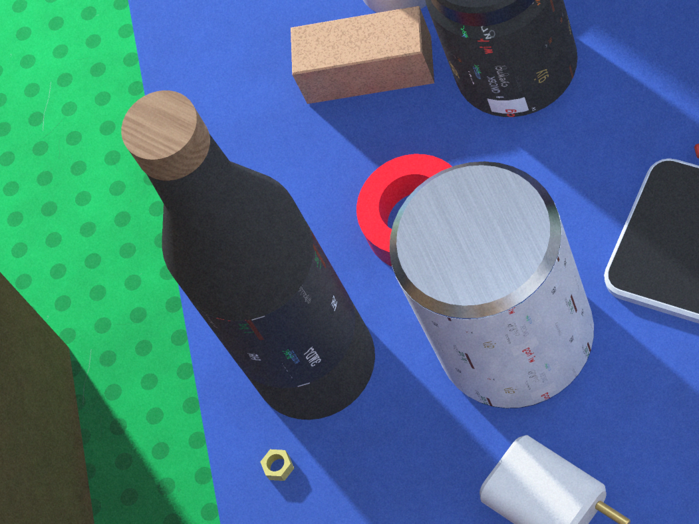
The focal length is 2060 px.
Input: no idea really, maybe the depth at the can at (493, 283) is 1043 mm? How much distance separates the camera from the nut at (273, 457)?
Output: Approx. 961 mm.
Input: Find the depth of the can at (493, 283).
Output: Approx. 854 mm.
